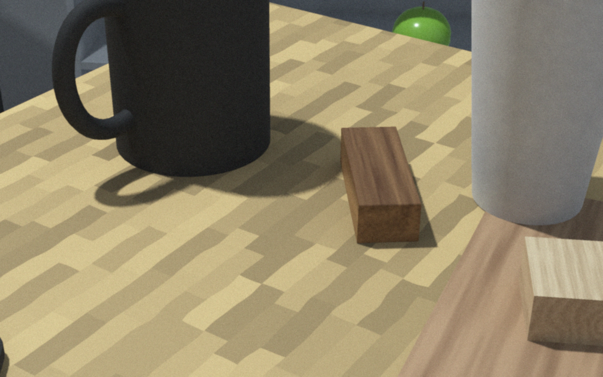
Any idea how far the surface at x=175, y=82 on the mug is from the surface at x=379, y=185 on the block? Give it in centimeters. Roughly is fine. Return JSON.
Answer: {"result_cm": 10}
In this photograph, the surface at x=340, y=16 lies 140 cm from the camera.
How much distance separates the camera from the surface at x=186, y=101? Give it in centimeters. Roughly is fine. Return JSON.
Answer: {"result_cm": 44}
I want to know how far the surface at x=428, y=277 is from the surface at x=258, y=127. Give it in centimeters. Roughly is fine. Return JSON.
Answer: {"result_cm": 12}
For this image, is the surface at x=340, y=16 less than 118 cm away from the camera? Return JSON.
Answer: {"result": false}
